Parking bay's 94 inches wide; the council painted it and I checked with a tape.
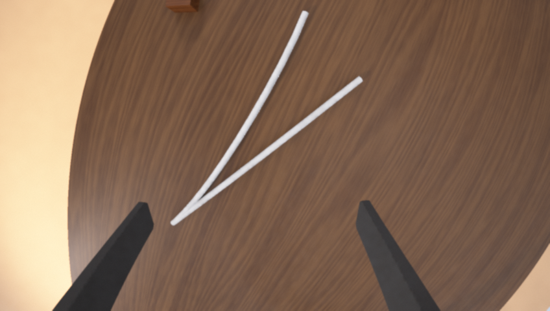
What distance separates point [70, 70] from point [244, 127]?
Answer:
42 inches
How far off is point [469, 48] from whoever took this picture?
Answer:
8 inches
